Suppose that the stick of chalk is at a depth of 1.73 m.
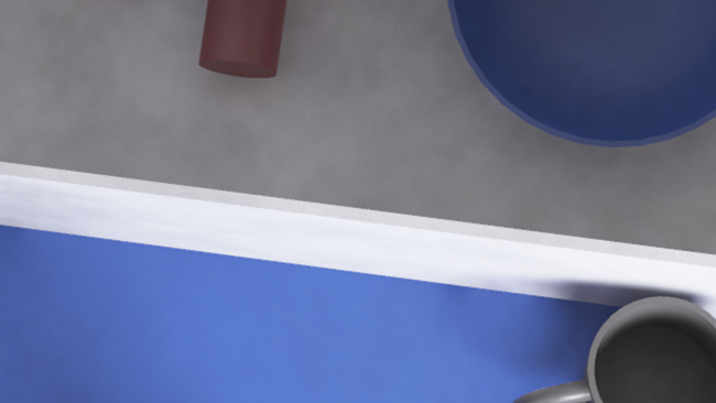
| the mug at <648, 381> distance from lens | 1.71 m |
